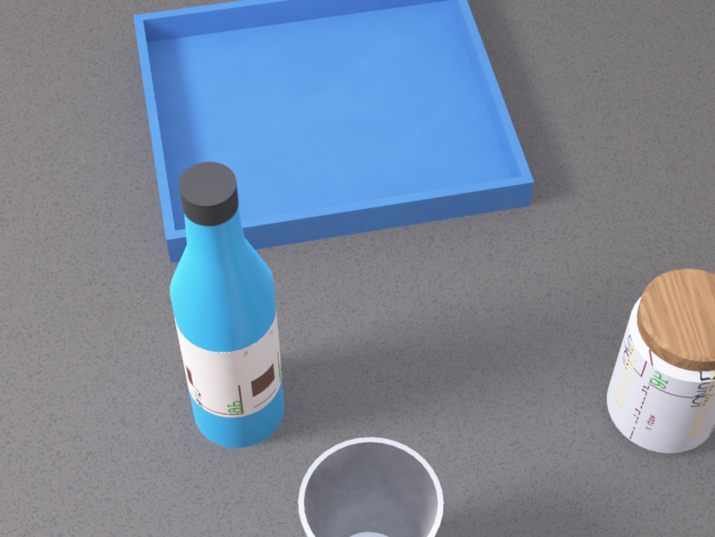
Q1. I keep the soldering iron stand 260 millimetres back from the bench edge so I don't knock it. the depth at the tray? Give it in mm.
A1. 1015 millimetres

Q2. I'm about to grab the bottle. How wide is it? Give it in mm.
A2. 58 millimetres

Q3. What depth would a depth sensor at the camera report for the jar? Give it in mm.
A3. 769 millimetres

